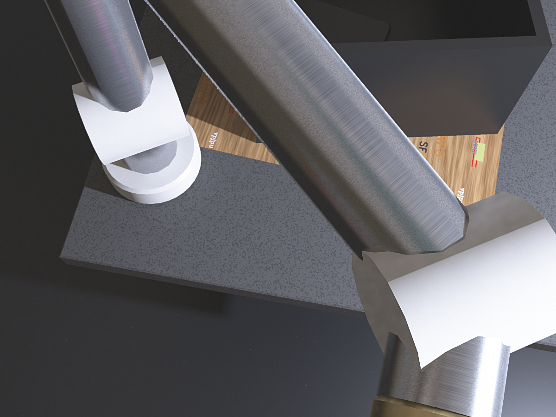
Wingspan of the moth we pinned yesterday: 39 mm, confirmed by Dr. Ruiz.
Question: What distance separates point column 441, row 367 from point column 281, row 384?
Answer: 955 mm.

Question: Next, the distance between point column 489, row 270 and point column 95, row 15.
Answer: 381 mm.

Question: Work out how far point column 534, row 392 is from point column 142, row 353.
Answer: 796 mm.

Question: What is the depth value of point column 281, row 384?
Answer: 1223 mm.

